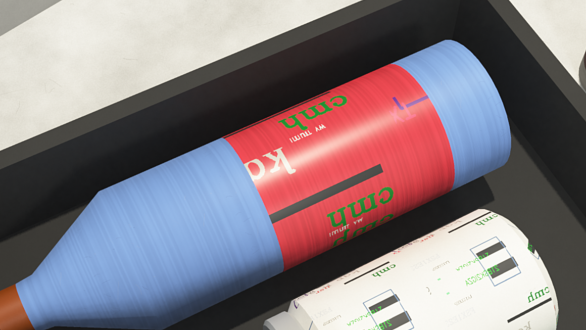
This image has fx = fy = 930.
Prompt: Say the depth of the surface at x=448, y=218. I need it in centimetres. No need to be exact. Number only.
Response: 60

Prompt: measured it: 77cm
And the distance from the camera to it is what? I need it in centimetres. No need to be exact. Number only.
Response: 77

